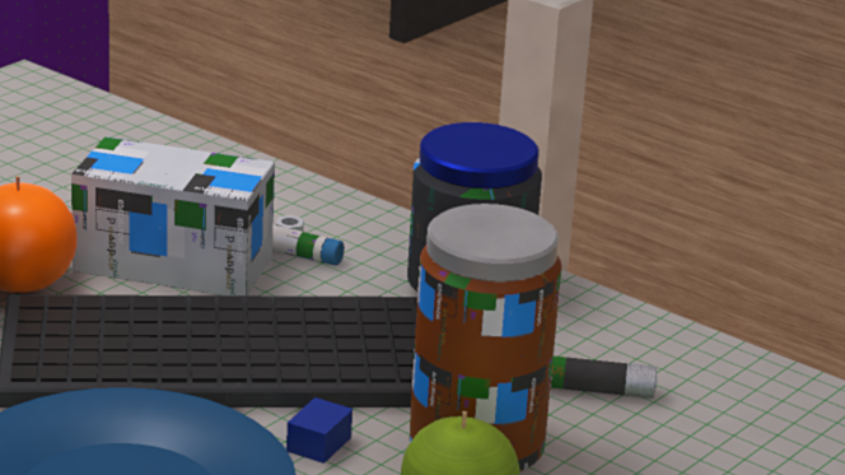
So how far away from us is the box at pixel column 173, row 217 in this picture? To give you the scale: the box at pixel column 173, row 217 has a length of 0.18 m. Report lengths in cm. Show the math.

Real size = 18.0 cm (your figure)
Edge pixels: (71, 202), (273, 232)
Size in the image = √((273 - 71)² + (232 - 202)²) = 204 px
Focal length ≈ 2340 px
Depth = focal length · real size / size in the image = 2340 · 18.0 / 204 = 206.5 cm
